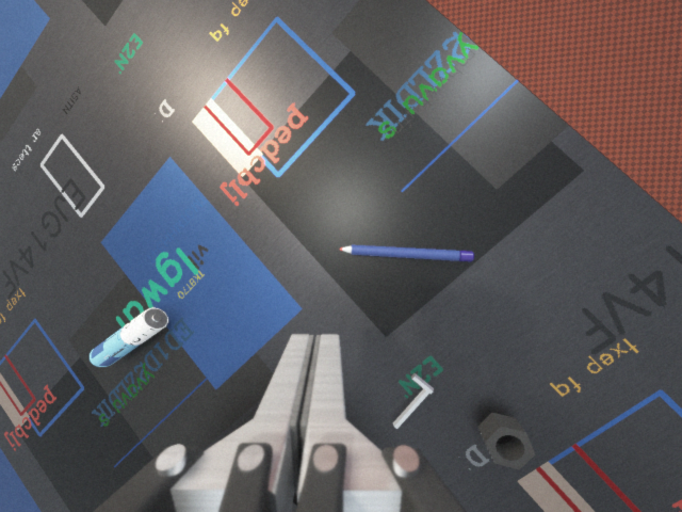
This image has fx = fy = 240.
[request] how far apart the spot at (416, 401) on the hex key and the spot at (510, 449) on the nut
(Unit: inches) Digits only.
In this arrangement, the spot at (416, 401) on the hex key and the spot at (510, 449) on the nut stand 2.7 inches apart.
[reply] 2.7
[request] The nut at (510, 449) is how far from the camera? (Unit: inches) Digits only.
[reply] 6.5
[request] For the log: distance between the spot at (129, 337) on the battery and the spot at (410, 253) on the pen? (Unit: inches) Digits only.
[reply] 9.7
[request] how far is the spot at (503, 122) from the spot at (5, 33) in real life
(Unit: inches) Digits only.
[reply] 19.4
